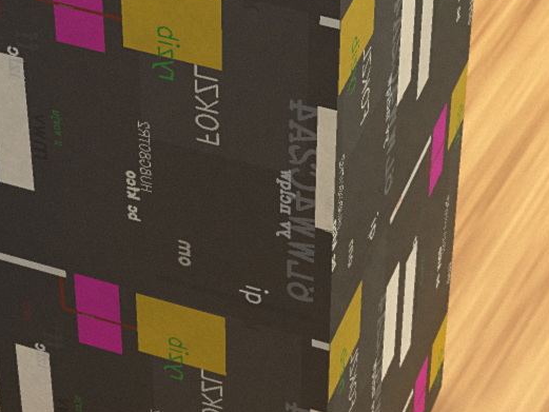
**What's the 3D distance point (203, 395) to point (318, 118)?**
About 5.6 cm

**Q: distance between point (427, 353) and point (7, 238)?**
About 8.6 cm

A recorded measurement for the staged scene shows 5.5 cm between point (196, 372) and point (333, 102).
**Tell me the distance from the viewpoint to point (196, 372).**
About 29.7 cm

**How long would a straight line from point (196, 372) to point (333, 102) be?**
5.5 cm

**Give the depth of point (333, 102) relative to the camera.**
About 25.7 cm

